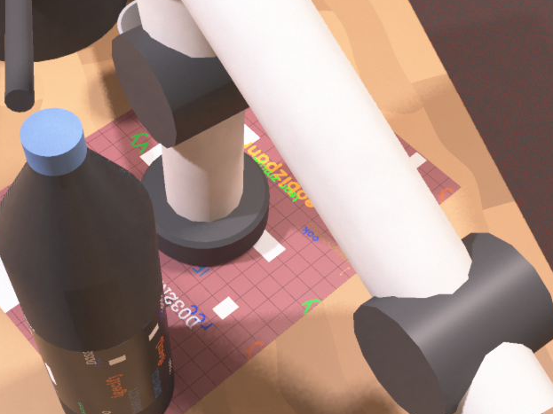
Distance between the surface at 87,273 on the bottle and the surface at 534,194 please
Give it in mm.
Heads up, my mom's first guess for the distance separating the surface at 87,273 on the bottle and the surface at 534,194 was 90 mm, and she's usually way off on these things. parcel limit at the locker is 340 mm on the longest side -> approx 1443 mm
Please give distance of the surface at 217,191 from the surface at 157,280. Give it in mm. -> Roughly 177 mm.
